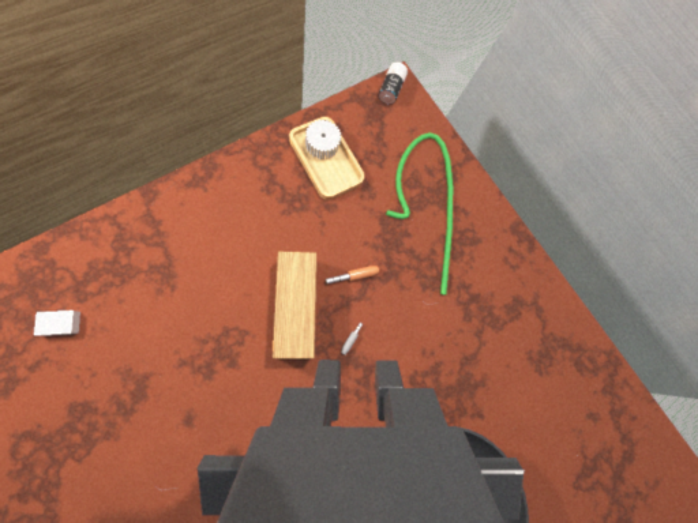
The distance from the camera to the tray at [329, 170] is 48 centimetres.
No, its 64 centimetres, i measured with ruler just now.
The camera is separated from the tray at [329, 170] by 64 centimetres.
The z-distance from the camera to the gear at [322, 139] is 62 centimetres.
